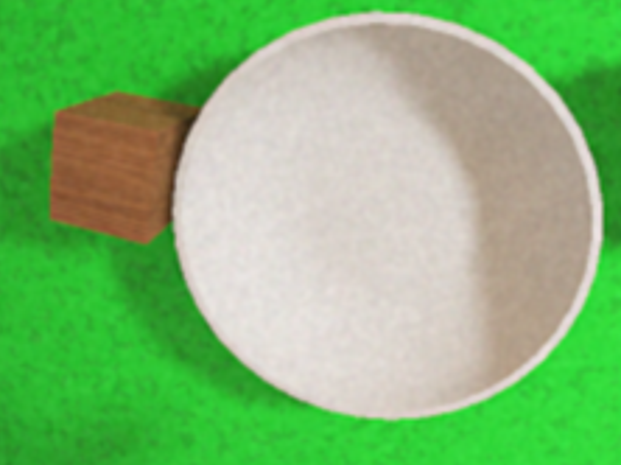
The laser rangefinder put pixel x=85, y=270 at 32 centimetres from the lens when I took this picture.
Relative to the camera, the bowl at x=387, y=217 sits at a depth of 27.3 centimetres.
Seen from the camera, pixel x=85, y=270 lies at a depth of 32 centimetres.
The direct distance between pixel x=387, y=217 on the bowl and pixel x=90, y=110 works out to 13.8 centimetres.
